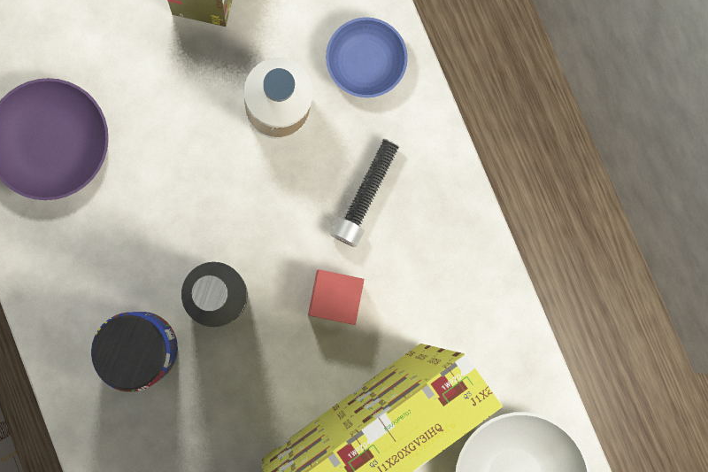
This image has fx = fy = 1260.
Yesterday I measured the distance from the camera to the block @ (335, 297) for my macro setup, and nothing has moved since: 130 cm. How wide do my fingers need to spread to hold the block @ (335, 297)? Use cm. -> 4.9
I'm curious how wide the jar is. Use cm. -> 8.4
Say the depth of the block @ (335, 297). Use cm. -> 130
